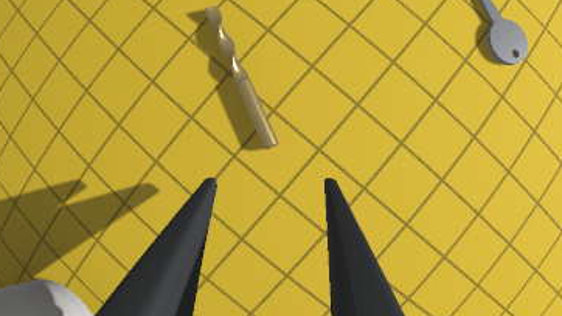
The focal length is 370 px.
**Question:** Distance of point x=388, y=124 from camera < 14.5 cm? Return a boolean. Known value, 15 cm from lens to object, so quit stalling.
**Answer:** false

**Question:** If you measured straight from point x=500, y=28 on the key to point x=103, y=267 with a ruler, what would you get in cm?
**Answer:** about 22.1 cm

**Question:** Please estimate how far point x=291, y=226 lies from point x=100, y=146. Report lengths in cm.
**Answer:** about 9.4 cm

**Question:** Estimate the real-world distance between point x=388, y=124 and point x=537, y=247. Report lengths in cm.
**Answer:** about 10.2 cm

